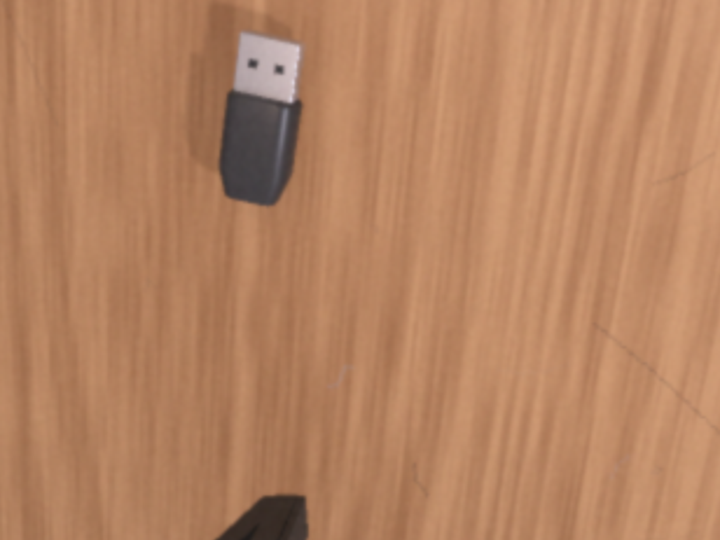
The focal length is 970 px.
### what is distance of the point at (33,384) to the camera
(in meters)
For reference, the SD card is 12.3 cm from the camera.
0.242

